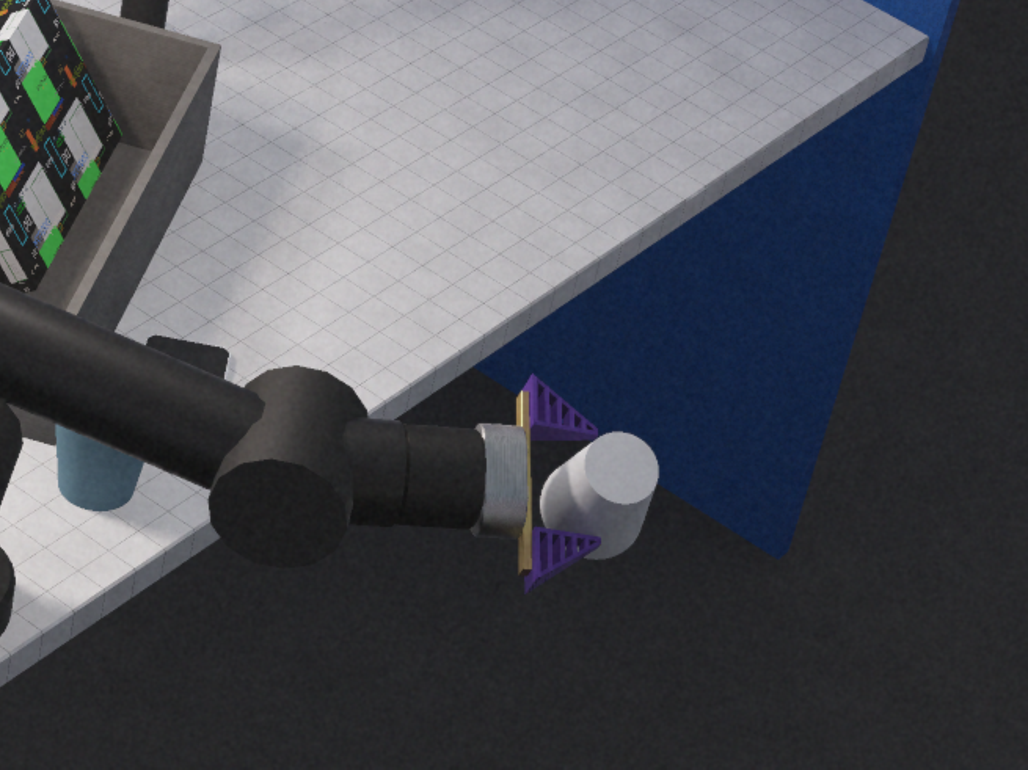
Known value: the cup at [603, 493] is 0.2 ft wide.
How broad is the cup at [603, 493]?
0.2 ft wide.
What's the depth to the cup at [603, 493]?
Depth: 7 ft.
